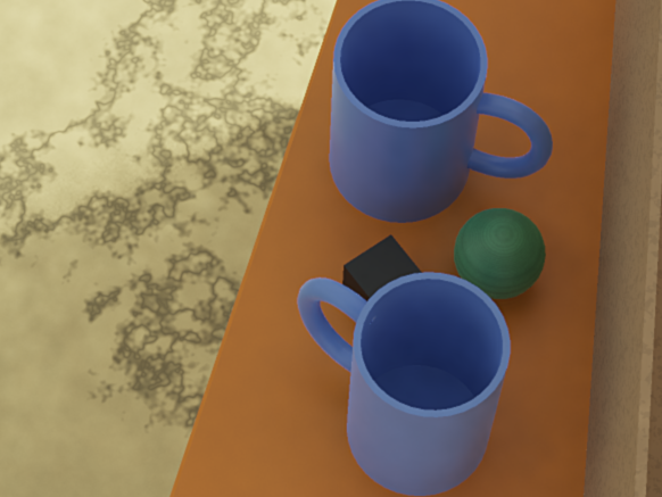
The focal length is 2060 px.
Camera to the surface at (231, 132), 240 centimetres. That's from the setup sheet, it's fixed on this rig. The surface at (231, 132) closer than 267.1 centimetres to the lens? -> yes
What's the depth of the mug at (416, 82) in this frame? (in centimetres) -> 121.7 centimetres
